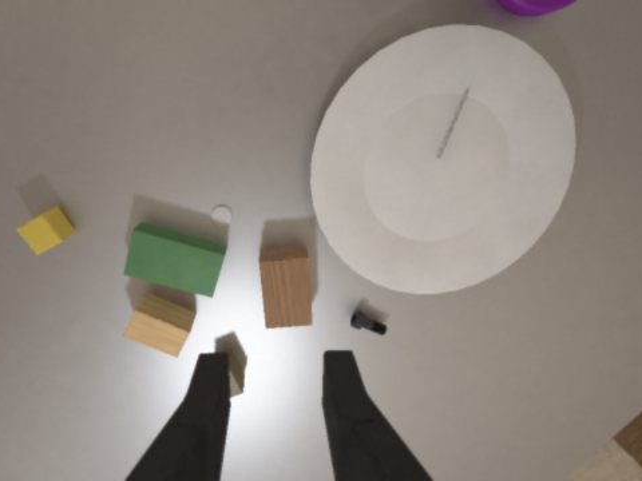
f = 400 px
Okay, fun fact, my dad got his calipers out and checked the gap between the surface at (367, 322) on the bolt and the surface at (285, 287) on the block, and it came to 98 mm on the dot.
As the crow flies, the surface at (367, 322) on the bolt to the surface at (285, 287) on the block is 98 mm.
